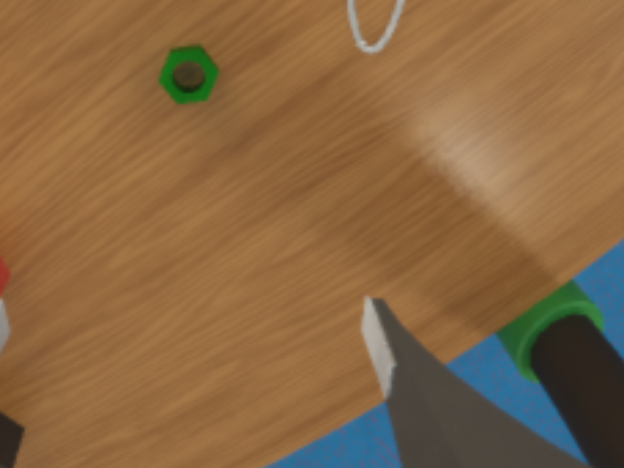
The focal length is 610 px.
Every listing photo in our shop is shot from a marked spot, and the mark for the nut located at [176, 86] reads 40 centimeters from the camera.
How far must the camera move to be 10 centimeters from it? 30 centimeters.
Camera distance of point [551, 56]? About 44.9 centimeters.
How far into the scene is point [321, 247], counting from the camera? About 49.5 centimeters.
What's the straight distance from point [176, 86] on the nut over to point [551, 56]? About 29.3 centimeters.
